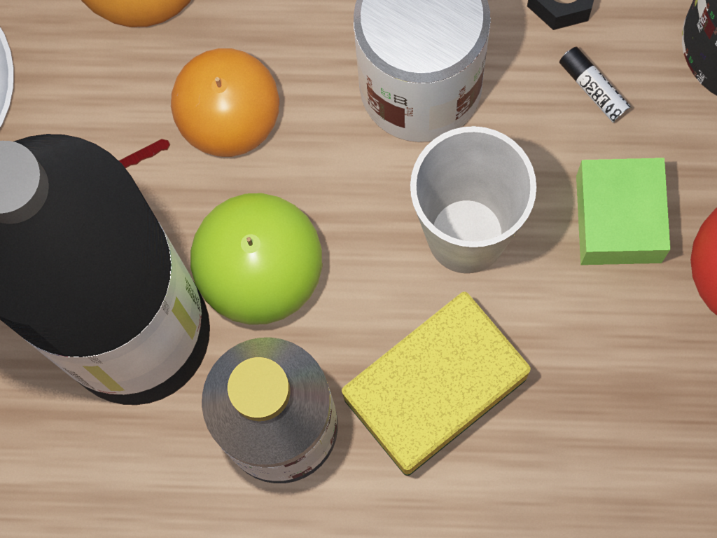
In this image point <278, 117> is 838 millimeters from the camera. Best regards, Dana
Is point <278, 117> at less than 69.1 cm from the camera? nope
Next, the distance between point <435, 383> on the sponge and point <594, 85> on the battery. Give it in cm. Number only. 18.2
